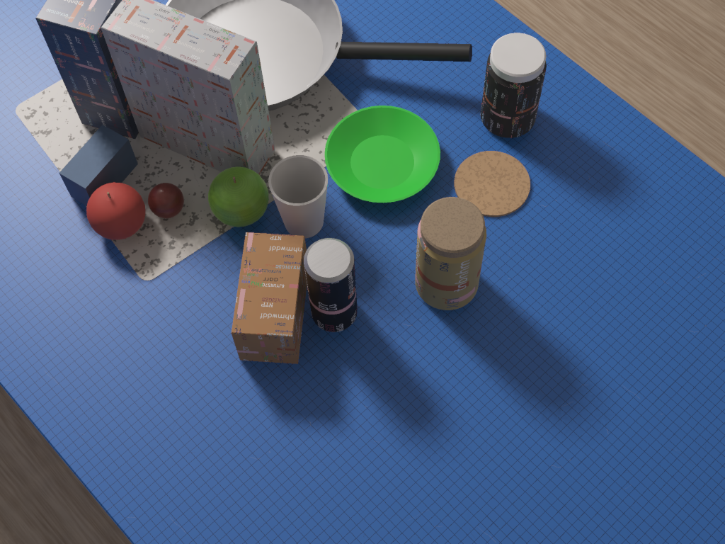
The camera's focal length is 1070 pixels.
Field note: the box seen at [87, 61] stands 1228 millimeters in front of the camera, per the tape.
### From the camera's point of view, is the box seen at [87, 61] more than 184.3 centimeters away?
no

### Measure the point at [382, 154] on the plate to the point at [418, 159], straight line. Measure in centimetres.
4.6 centimeters

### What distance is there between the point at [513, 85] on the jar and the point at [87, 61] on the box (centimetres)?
49.2 centimeters

